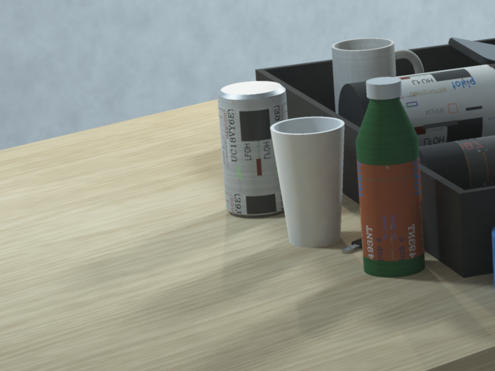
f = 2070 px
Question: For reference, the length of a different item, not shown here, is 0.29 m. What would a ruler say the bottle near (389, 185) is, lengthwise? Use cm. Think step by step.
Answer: Depth ≈ 177.7 cm
Opposite edges: (383, 77), (394, 277)
Apparent size = √((394 − 383)² + (277 − 77)²) = 200 px
Actual size = depth × apparent size ÷ focal length = 177.7 × 200 ÷ 2070 = 17.2 cm
